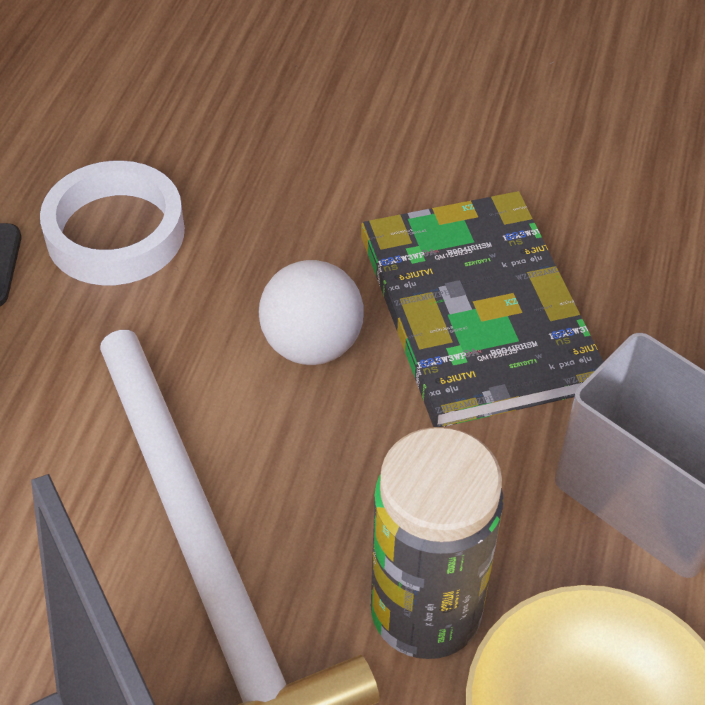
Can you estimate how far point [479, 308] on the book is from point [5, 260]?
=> 32.8 cm.
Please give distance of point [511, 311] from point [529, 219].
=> 8.6 cm.
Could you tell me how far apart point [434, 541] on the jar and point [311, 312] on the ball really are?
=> 22.1 cm.
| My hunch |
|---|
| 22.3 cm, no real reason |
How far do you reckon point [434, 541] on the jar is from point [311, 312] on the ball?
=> 22.1 cm.
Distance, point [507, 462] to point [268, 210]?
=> 26.6 cm.
